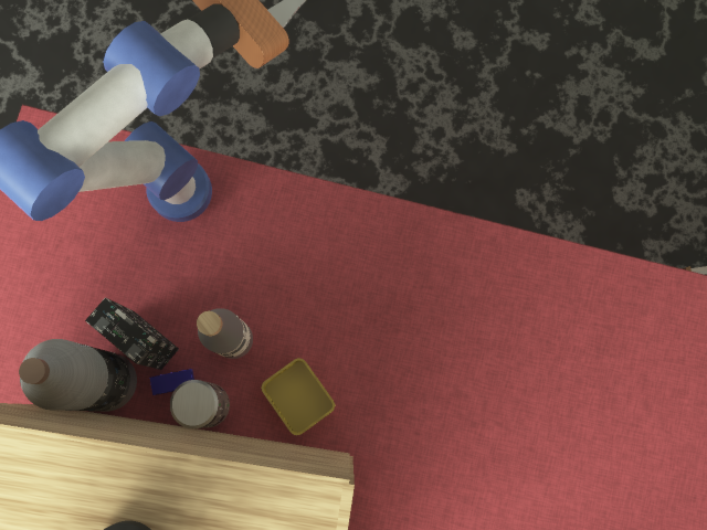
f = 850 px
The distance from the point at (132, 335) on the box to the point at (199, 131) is 111.2 centimetres.
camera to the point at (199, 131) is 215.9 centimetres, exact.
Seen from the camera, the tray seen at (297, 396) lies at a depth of 127.9 centimetres.
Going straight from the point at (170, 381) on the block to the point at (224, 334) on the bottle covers 20.1 centimetres.
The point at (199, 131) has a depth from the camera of 215.9 centimetres.
